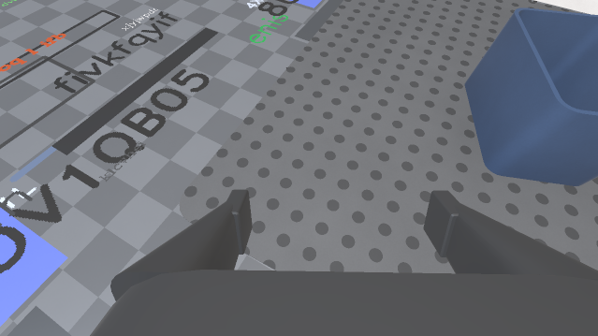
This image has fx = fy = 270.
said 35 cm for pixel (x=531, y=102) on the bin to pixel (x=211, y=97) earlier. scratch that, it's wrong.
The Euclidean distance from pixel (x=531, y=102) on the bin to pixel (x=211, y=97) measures 20 cm.
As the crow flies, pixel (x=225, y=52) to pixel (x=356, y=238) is 19 cm.
